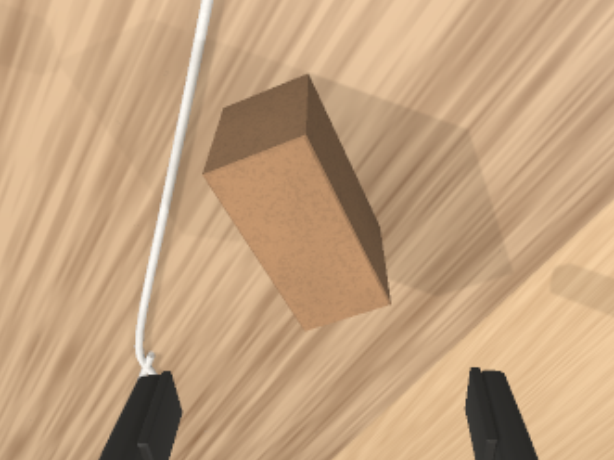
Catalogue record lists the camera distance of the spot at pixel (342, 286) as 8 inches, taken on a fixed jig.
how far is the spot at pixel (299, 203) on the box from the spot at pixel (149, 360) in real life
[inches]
It comes to 6 inches.
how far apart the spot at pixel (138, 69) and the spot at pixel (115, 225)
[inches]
I get 3 inches.
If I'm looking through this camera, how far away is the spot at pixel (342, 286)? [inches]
The stated value is 8 inches.
